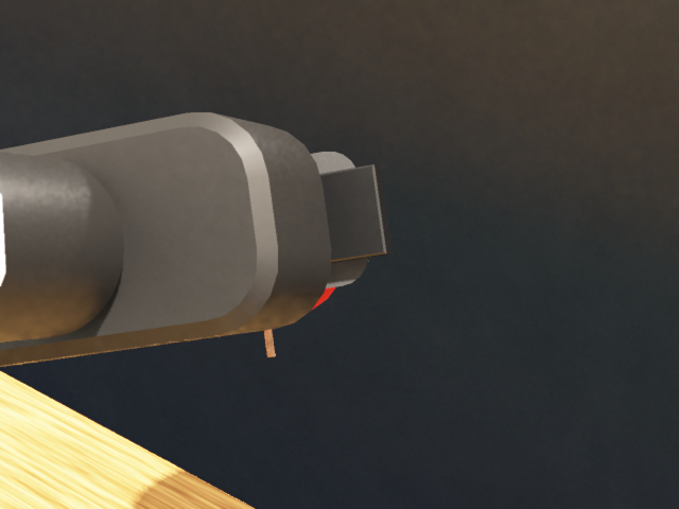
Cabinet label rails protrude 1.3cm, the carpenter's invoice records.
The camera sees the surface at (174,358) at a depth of 100.2cm.
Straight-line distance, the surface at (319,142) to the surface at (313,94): 2.9cm.
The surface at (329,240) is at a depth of 35.3cm.
